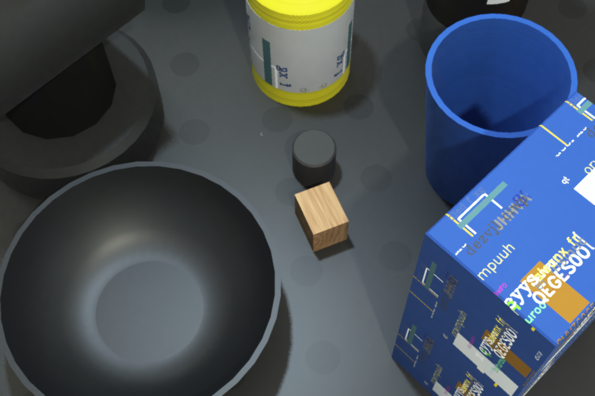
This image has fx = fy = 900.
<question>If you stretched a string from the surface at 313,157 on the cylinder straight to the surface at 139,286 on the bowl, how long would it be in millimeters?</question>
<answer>About 120 mm apart.</answer>
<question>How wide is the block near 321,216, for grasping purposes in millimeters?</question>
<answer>24 mm wide.</answer>
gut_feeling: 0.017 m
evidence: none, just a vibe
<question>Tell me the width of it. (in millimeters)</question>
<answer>Looks like 24 mm.</answer>
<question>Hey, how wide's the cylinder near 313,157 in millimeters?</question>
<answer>That'd be about 24 mm.</answer>
